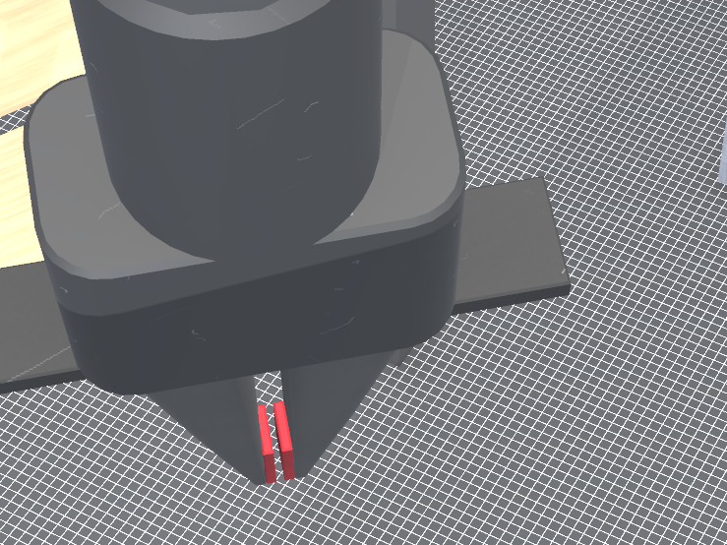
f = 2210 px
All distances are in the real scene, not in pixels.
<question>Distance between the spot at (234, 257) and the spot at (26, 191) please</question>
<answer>Just about 1783 mm.</answer>
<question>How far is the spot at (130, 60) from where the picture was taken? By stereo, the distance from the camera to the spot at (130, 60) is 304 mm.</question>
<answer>The depth is 304 mm.</answer>
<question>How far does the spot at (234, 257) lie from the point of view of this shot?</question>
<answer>That's 353 mm.</answer>
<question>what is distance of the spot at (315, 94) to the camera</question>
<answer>314 mm.</answer>
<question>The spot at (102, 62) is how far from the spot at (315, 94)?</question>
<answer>Straight line: 30 mm.</answer>
